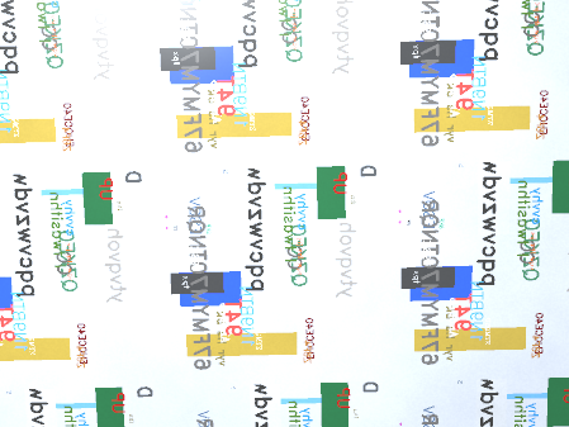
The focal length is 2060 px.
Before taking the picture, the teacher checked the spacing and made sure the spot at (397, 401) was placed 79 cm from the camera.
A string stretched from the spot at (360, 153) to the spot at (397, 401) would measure 10 cm.
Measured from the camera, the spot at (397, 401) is 79 cm away.
